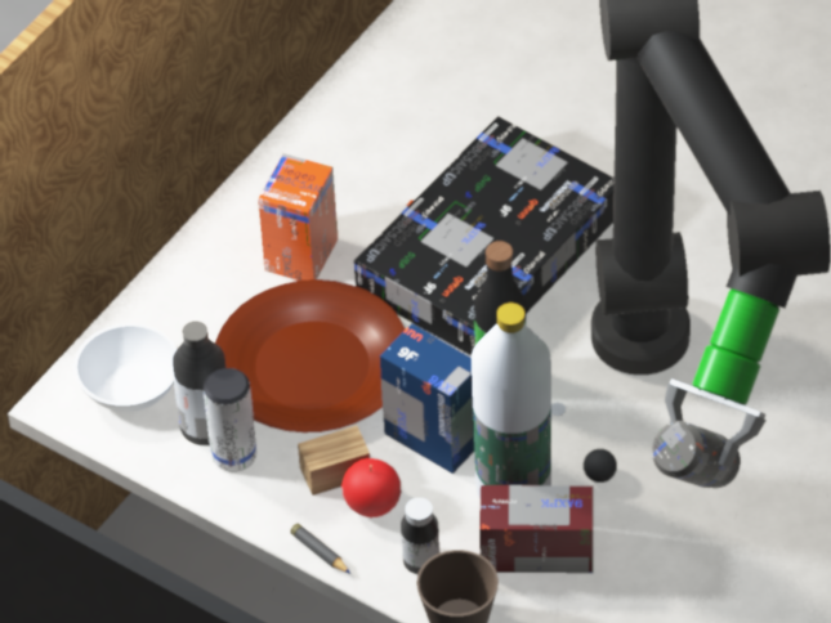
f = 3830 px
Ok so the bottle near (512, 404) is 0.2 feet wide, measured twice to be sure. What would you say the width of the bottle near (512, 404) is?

I'll go with the given 0.2 feet.

